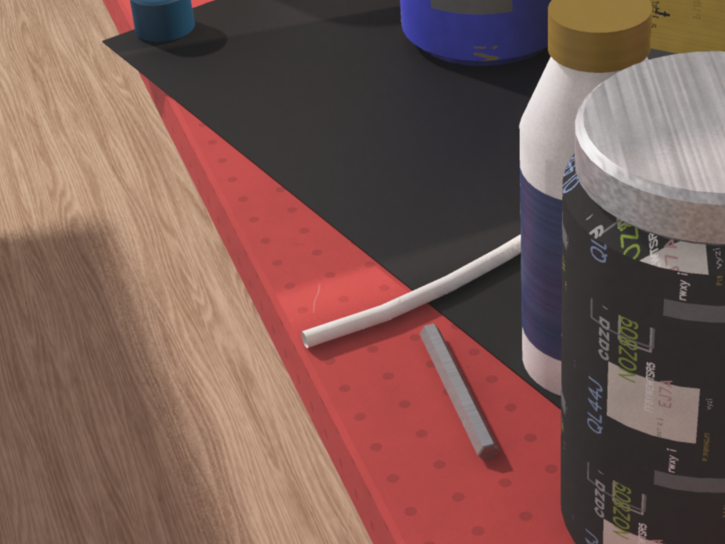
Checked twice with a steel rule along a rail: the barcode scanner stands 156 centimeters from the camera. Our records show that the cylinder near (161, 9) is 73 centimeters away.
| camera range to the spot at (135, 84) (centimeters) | 223.3 |
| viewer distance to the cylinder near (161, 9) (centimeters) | 73 |
